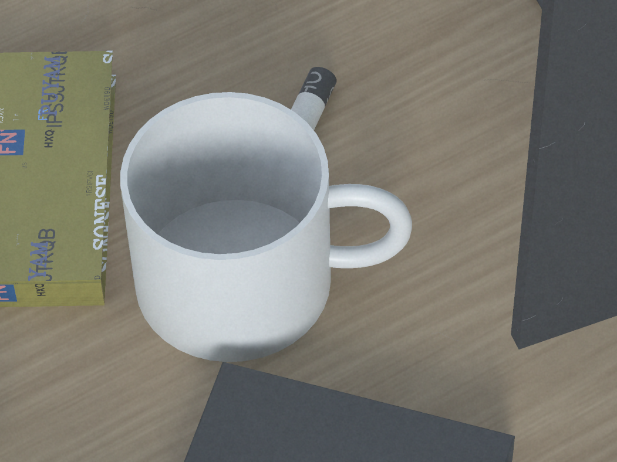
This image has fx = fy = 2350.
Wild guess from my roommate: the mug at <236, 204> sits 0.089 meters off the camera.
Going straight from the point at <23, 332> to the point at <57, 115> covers 0.112 meters.
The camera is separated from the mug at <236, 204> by 1.105 meters.
